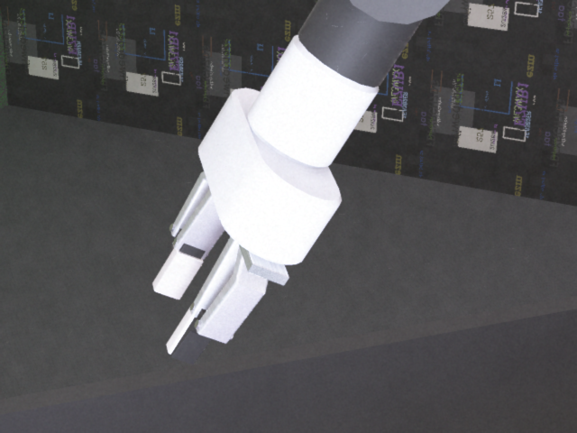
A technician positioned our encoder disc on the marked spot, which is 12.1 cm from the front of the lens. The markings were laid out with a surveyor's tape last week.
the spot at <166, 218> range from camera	354.9 cm
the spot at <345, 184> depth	377.5 cm
